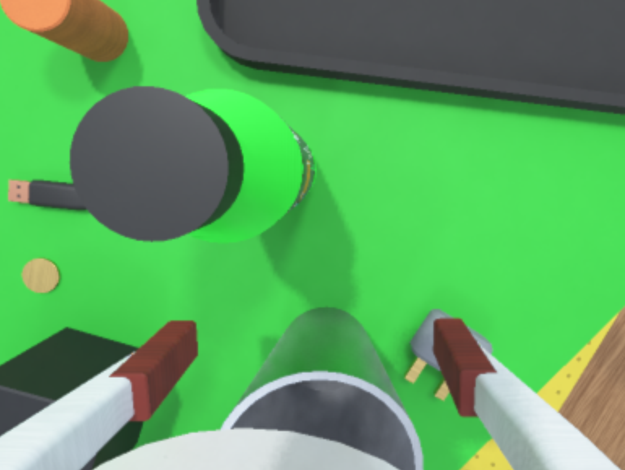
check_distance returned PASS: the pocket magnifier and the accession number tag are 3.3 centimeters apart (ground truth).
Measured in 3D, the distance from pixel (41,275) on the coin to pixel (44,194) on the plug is 5 centimeters.
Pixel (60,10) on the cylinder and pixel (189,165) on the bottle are 15 centimeters apart.
